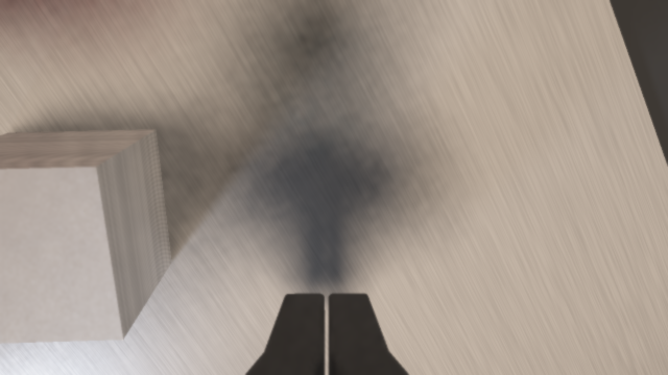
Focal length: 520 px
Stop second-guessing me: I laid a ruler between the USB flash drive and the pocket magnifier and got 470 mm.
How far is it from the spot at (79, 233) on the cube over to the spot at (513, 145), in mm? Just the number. 86
